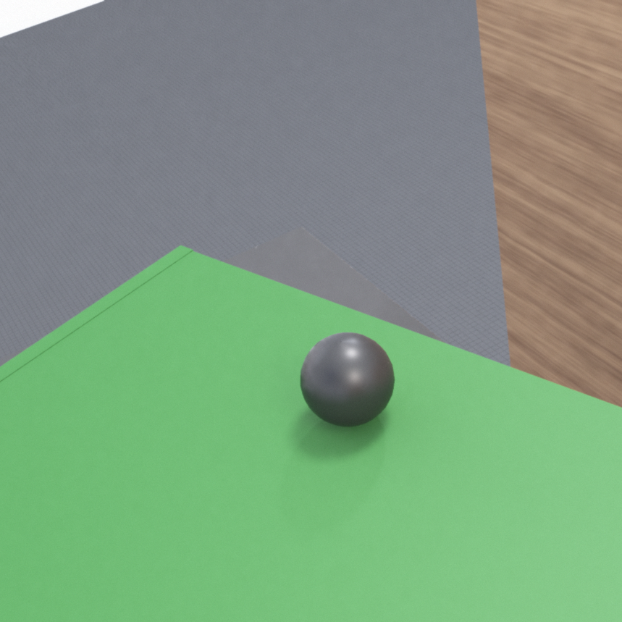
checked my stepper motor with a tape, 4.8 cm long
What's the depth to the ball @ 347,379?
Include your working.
True span ≈ 3.9 cm
Endpoints: (314, 346), (380, 412)
Apparent span = sqrt((380 - 314)^2 + (412 - 346)^2) = 93 px
Focal length ≈ 1070 px
Distance from the camera = focal length * true span / apparent span = 1070 * 3.9 / 93 = 44.9 cm
